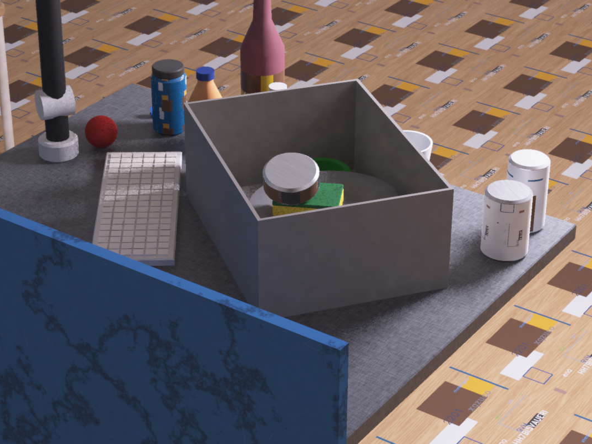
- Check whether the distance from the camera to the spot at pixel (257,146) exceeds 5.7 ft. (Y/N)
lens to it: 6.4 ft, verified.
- Y
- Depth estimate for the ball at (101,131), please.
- 6.7 ft
